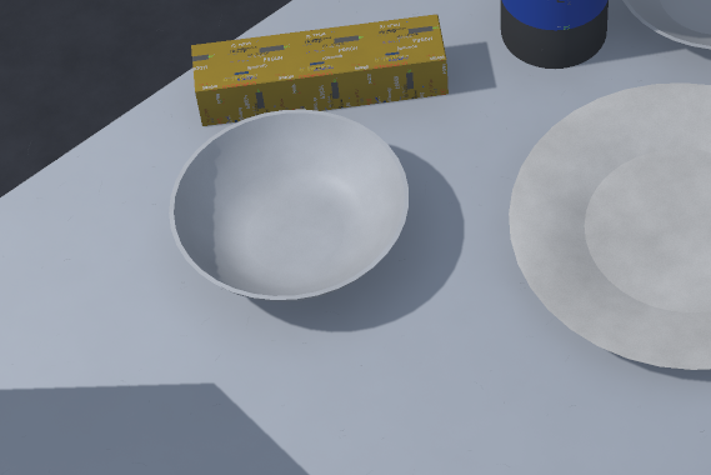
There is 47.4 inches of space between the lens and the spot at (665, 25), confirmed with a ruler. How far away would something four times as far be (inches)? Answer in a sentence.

It works out to 189.6 inches.

